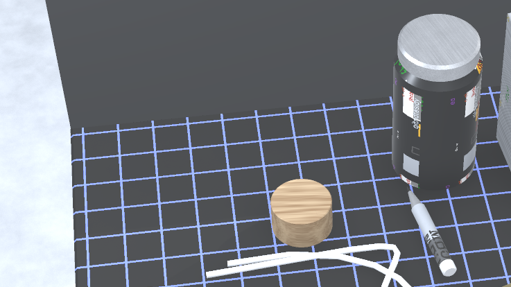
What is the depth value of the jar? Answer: 1.061m
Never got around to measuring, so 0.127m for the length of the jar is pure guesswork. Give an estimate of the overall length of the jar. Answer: 0.131m
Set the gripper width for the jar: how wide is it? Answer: 0.06m
